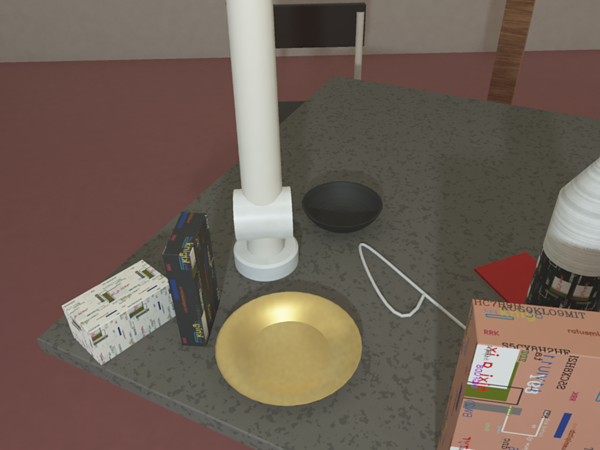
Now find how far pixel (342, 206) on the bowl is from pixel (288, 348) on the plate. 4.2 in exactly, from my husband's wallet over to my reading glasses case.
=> about 14 in
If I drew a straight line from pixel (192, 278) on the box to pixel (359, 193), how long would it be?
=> about 17.2 in
